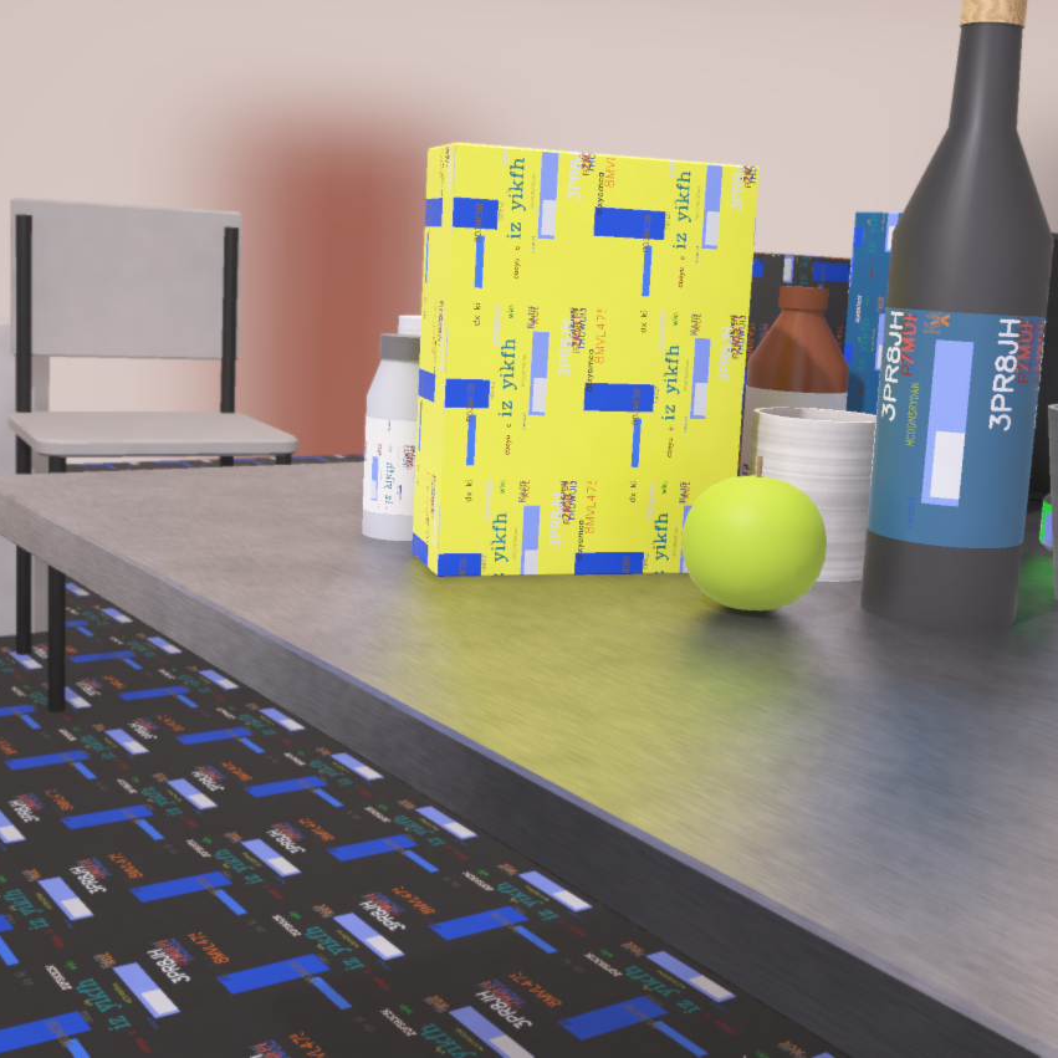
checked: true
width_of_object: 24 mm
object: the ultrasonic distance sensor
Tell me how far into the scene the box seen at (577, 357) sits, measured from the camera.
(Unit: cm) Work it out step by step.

True size ≈ 17.2 cm
Opposite edges: (420, 358), (744, 374)
Size in pixels = √((744 − 420)² + (374 − 358)²) = 324 px
Focal length ≈ 1530 px
Distance = focal length × true size / size in pixels = 1530 × 17.2 / 324 = 81.2 cm
